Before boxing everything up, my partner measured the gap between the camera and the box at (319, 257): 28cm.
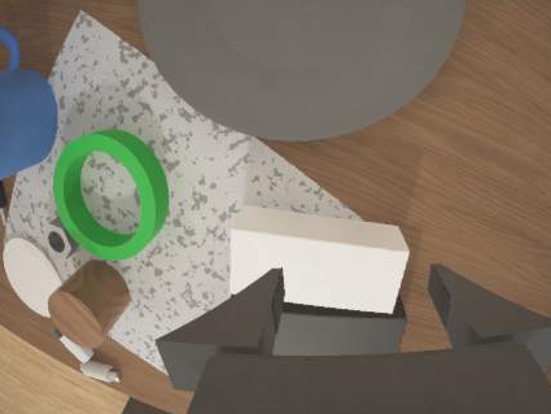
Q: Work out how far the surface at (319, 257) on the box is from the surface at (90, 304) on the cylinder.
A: 24.6cm
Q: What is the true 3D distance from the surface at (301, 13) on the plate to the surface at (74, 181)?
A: I get 28.4cm.
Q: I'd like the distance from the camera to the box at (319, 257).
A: It's 28cm, as stated.
